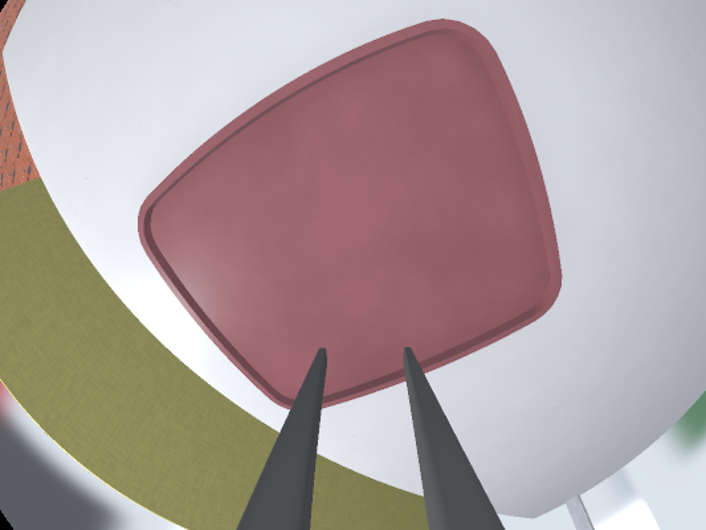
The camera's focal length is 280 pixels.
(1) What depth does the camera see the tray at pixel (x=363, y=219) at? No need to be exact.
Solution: I'd say 16 centimetres.
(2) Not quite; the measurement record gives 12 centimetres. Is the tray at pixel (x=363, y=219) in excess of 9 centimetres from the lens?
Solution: Yes.
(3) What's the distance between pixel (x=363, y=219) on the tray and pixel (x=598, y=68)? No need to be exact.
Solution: Straight line: 15 centimetres.
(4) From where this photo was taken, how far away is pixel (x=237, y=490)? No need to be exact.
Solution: That's 30 centimetres.
